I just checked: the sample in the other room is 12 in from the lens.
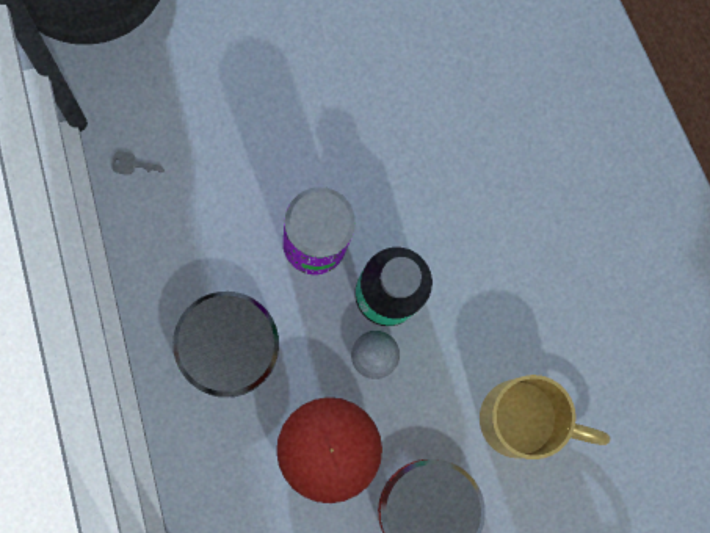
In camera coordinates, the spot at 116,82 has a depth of 51.9 in.
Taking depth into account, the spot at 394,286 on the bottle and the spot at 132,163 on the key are 10.5 in apart.
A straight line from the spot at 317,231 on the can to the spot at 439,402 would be 8.3 in long.
